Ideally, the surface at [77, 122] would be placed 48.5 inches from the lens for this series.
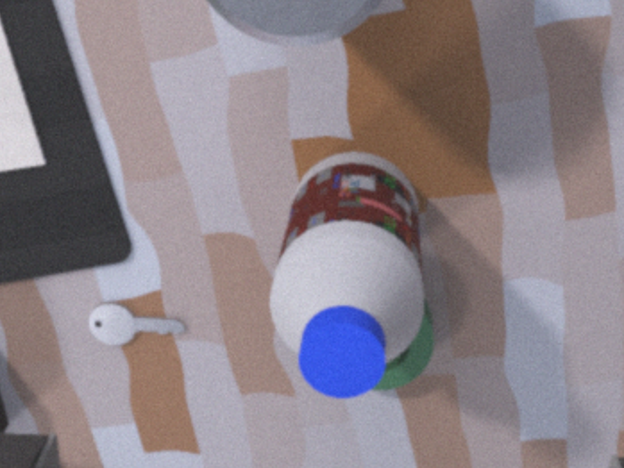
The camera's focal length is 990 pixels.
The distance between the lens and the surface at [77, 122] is 17.9 inches.
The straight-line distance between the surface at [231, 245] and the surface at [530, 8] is 6.8 inches.
